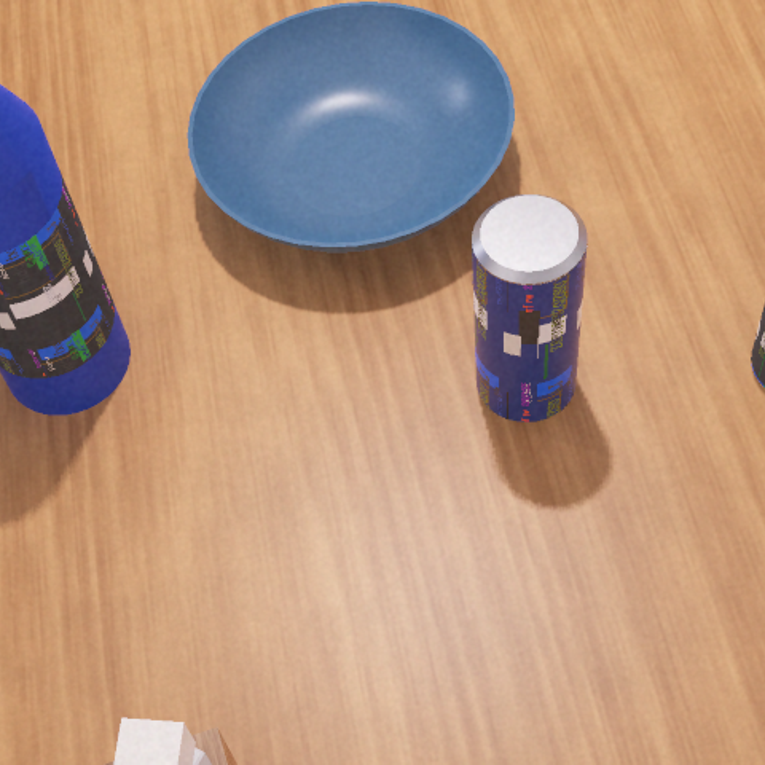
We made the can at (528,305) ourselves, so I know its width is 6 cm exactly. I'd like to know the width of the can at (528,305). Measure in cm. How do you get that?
Actual size ≈ 6.0 cm (as stated)
Answer: 6.0 cm
